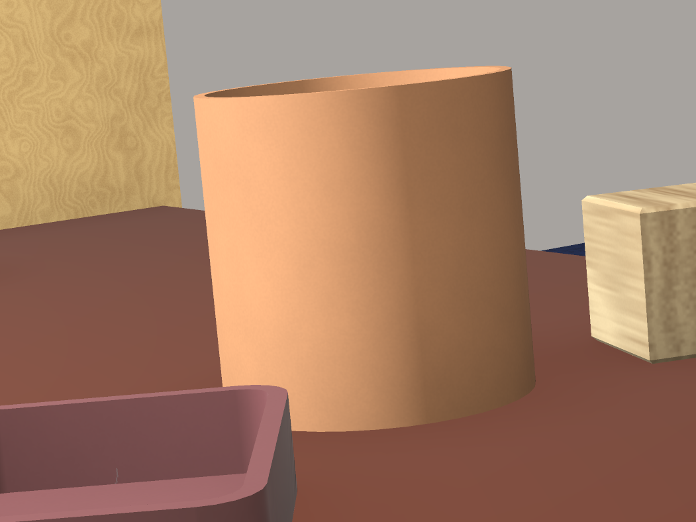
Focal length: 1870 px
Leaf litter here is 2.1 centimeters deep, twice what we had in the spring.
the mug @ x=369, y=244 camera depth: 48 centimeters
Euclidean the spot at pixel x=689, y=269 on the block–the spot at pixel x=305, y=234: 12.1 centimeters
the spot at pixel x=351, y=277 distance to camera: 48.2 centimeters
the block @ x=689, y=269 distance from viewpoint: 53.5 centimeters
